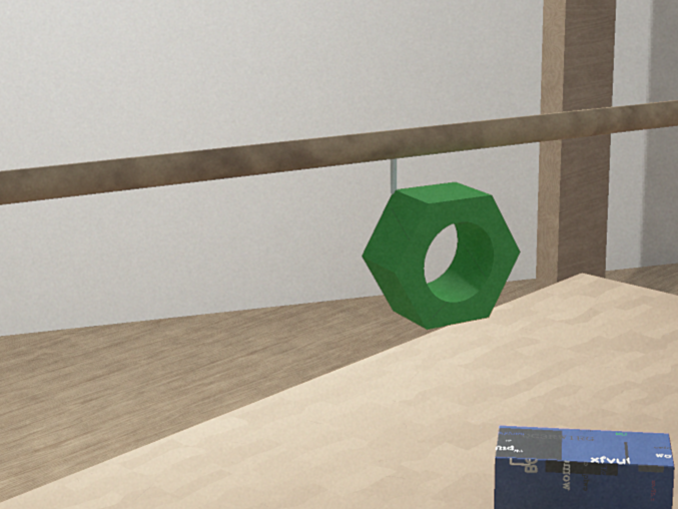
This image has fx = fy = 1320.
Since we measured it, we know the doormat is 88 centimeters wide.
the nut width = 3.6 centimeters
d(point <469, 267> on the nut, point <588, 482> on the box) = 66 centimeters
